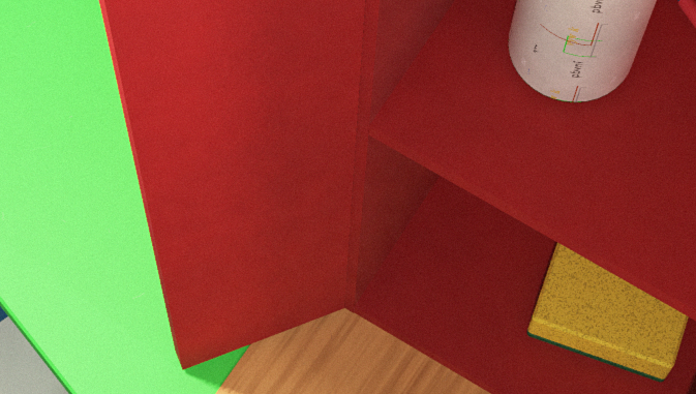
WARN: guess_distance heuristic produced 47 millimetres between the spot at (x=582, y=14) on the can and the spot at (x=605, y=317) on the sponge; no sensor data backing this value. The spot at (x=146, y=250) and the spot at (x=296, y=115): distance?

Approx. 348 millimetres.

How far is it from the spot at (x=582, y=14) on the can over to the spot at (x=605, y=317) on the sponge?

Approx. 349 millimetres.

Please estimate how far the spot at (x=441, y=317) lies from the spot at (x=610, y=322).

Approx. 112 millimetres.

